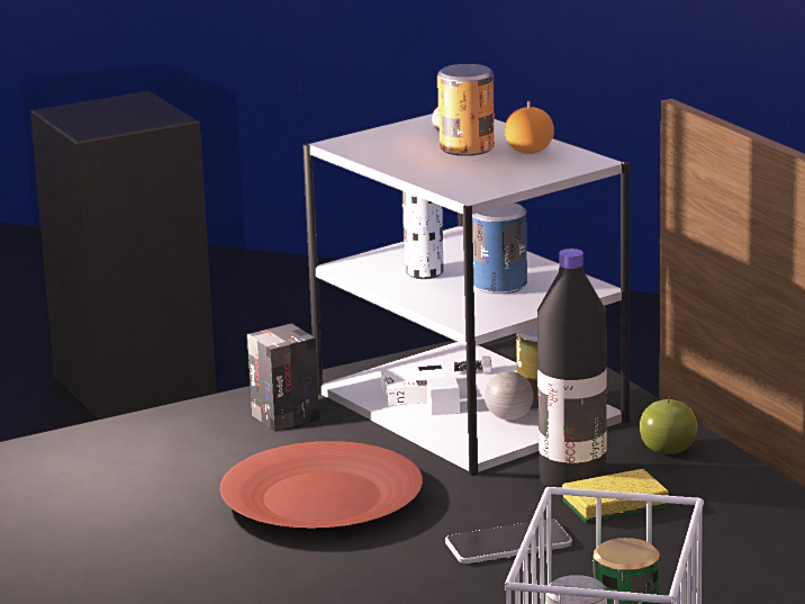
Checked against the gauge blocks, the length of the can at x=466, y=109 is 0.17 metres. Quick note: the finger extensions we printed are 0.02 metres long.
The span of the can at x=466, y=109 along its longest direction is 0.17 metres.
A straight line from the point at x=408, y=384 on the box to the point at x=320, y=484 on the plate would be 0.38 metres long.
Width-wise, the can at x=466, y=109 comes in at 0.1 metres.
